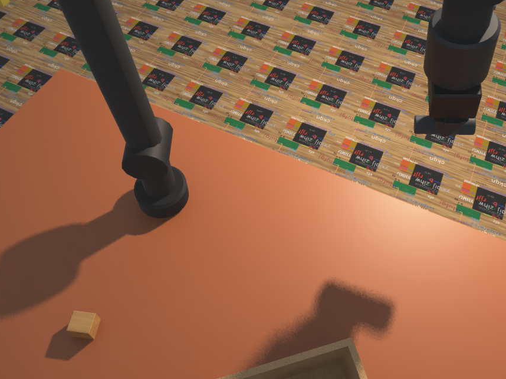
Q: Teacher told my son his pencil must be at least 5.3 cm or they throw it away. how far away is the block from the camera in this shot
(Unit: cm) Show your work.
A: Physical size ≈ 3.5 cm
Endpoints: (69, 322), (98, 326)
Apparent size = √((98 − 69)² + (326 − 322)²) = 29 px
Focal length ≈ 490 px
Depth = focal length × physical size / apparent size = 490 × 3.5 / 29 = 59.1 cm
